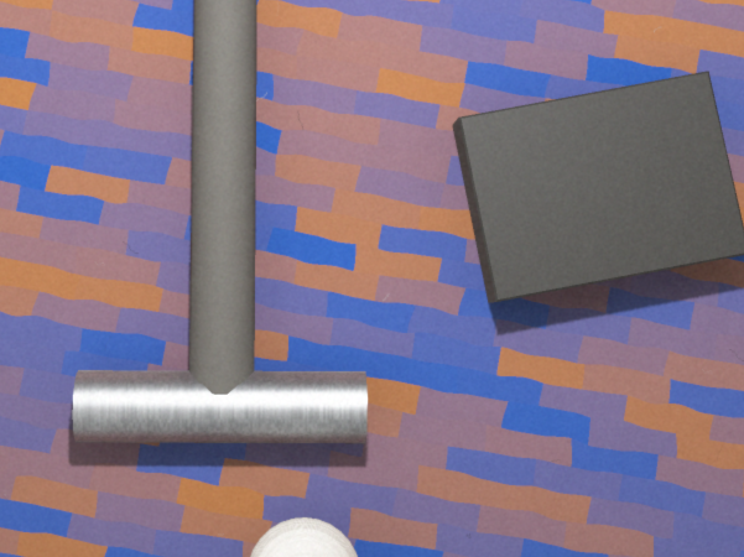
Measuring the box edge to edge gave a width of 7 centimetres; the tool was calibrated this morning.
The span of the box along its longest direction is 10 centimetres.
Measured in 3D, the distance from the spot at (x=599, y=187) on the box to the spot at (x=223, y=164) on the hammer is 14.3 centimetres.
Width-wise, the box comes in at 7 centimetres.
